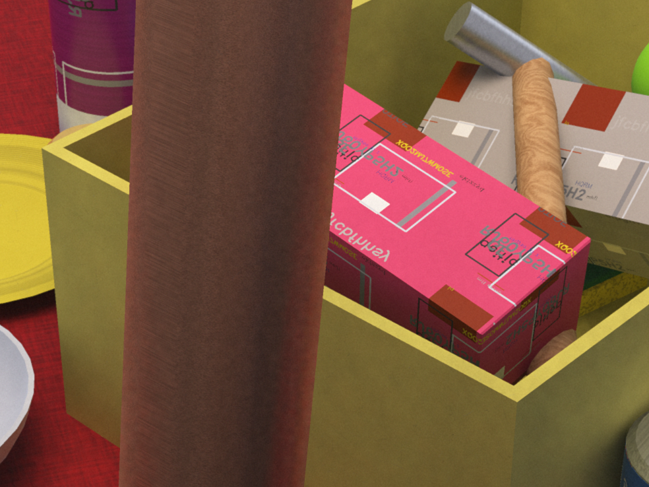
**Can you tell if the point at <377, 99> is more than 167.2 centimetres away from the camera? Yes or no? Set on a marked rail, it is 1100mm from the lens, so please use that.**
no

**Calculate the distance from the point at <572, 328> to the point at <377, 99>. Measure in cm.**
28.8 centimetres

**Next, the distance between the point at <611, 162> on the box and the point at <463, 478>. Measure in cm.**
27.3 centimetres

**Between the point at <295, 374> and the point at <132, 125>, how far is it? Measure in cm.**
10.3 centimetres

